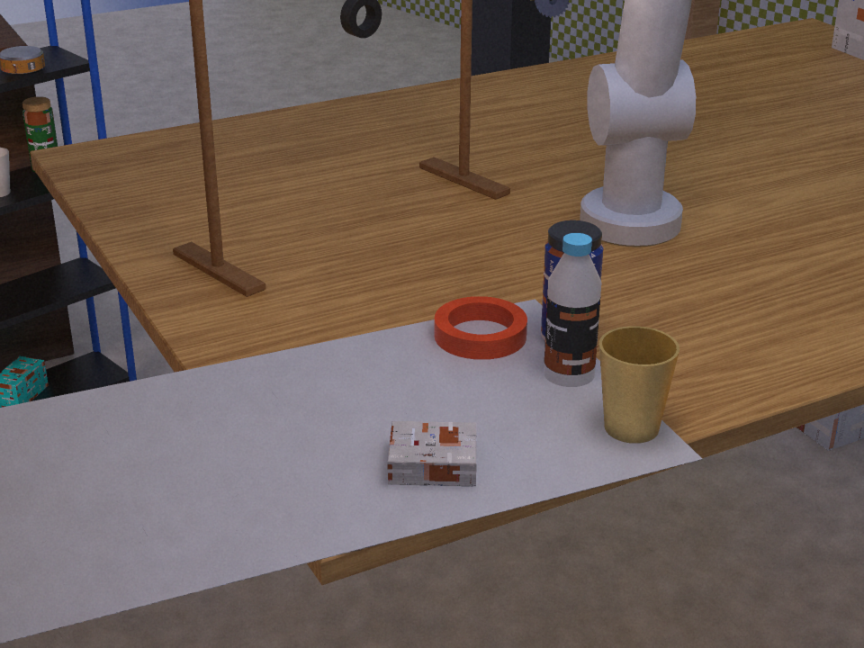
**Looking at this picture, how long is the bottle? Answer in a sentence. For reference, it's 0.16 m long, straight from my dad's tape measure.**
It's 0.16 m, as stated.

